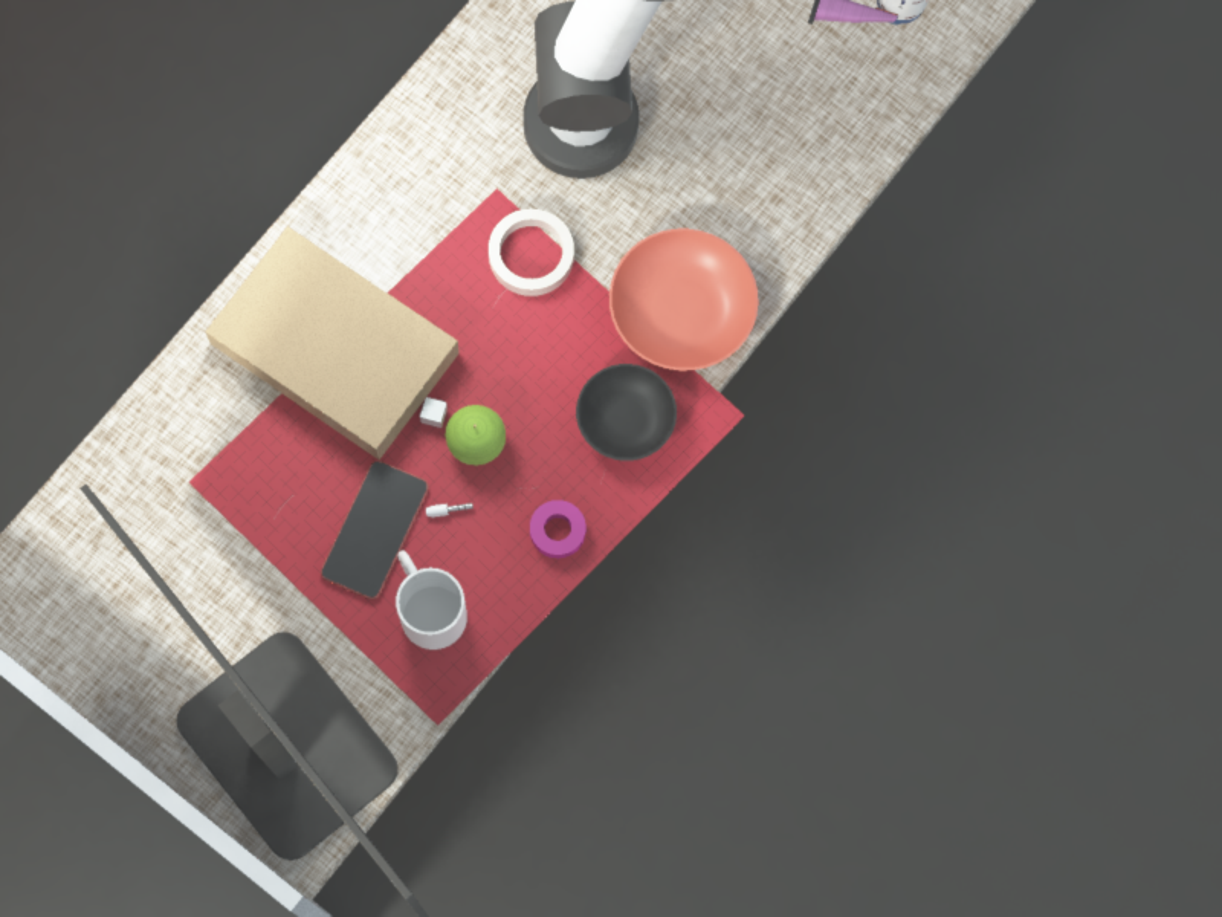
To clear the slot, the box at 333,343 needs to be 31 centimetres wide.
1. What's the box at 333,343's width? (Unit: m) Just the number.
0.17
